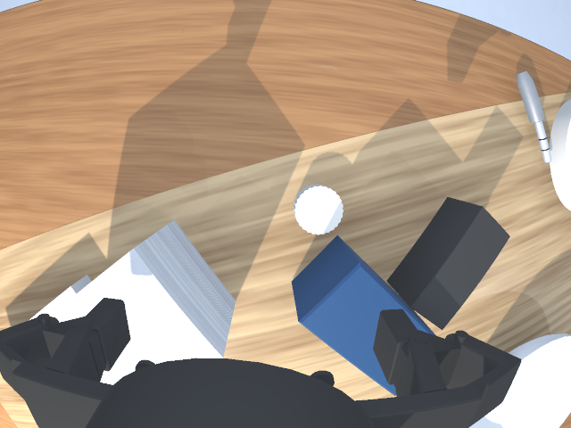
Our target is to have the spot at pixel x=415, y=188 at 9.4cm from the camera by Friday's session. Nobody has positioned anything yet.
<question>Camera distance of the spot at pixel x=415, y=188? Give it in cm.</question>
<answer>18</answer>
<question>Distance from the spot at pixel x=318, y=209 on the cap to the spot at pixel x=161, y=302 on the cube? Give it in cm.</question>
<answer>8.8</answer>
